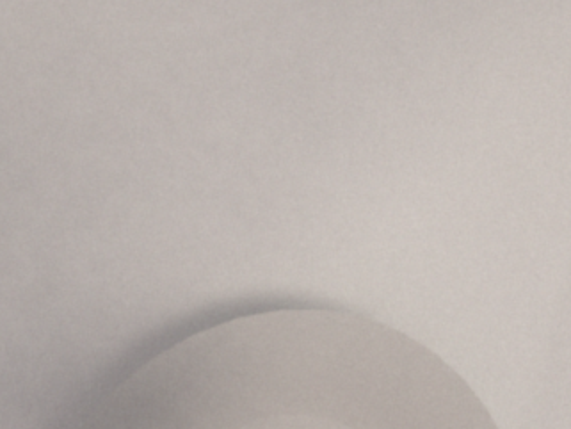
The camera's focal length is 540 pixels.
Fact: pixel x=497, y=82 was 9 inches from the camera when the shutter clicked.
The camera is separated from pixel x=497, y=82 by 9 inches.
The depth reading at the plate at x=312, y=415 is 7 inches.
